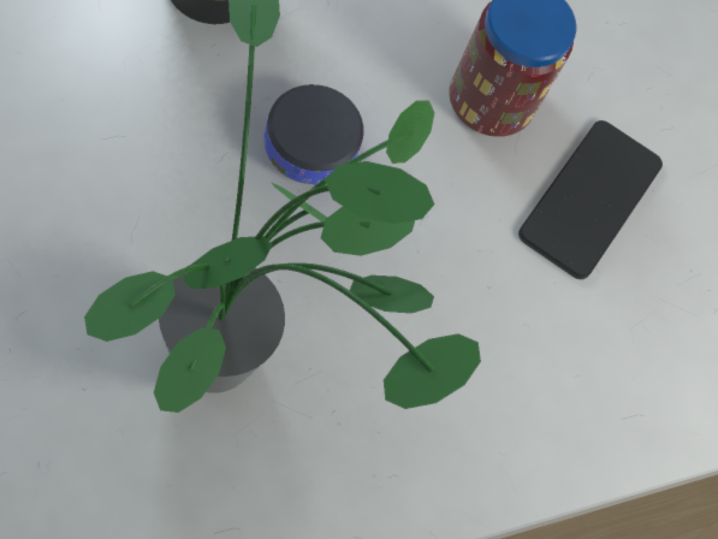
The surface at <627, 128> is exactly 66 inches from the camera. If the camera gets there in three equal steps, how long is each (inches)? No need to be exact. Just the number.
22
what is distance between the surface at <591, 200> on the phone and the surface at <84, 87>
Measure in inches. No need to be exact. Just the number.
23
